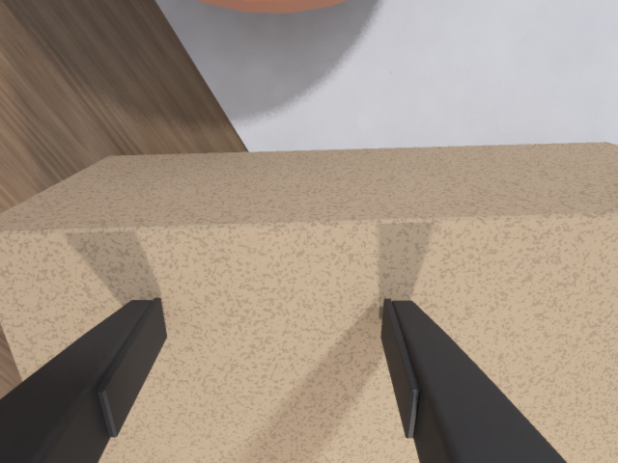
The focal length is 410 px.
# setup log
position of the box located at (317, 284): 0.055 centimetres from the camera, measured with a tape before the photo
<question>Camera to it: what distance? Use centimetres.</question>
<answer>That 0.055 centimetres doesn't fit this picture. I'd estimate 11.3 centimetres.</answer>
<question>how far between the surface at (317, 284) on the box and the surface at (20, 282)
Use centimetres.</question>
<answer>Roughly 7.9 centimetres</answer>
